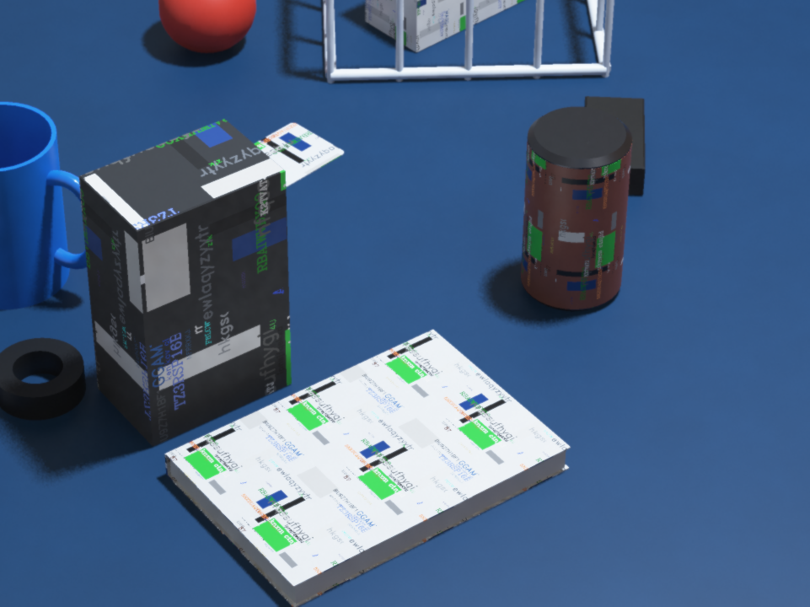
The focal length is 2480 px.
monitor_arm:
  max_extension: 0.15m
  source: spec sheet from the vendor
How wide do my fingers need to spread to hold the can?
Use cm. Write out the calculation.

Distance from the camera ≈ 158.2 cm
Opposite edges: (524, 206), (626, 211)
Apparent span = √((626 − 524)² + (211 − 206)²) = 102 px
True span = distance from the camera × apparent span ÷ focal length = 158.2 × 102 ÷ 2480 = 6.5 cm
